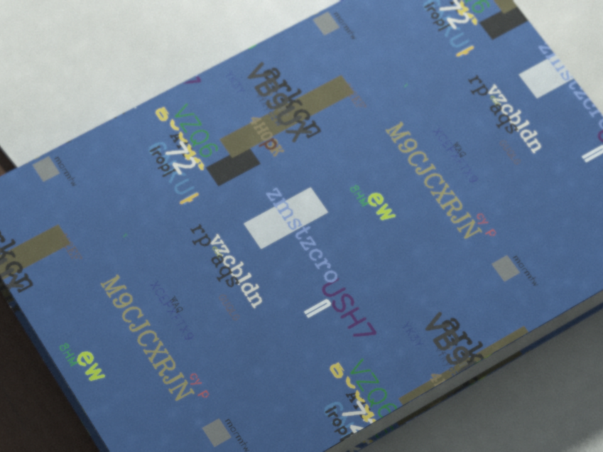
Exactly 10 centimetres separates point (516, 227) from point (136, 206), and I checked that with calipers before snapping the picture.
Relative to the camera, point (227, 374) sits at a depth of 56 centimetres.
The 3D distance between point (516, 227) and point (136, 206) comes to 10 centimetres.
